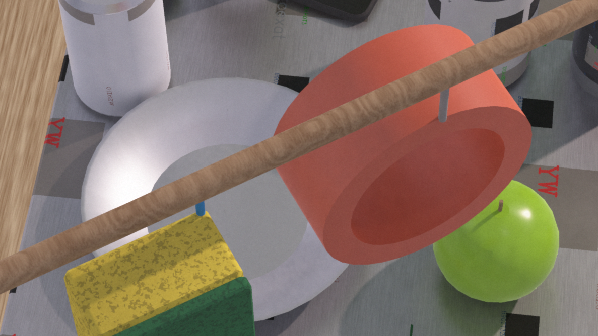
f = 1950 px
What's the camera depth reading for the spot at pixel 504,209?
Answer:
roughly 118.5 cm
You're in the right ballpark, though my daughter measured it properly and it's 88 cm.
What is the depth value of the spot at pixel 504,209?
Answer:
88 cm
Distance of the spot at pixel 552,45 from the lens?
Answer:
roughly 99.5 cm
